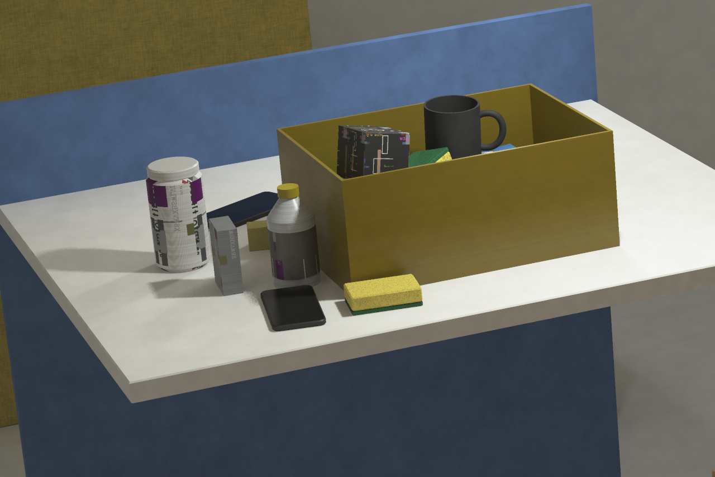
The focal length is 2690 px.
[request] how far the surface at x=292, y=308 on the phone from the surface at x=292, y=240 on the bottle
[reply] 0.11 metres
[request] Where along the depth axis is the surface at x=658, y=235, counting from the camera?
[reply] 3.82 metres
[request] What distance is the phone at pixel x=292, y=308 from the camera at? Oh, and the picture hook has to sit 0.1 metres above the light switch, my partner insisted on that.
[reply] 3.65 metres
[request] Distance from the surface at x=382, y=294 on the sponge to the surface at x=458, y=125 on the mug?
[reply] 0.32 metres
